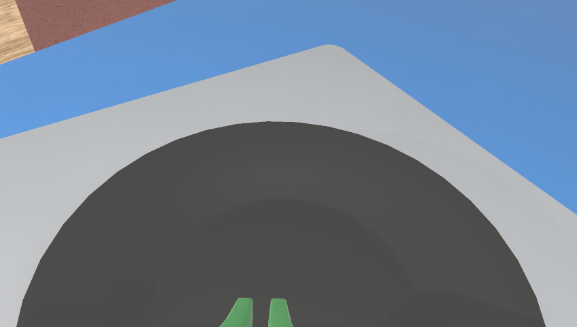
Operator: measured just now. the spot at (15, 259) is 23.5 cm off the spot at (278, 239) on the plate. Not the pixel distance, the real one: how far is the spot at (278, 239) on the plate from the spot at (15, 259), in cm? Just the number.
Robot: 23.5
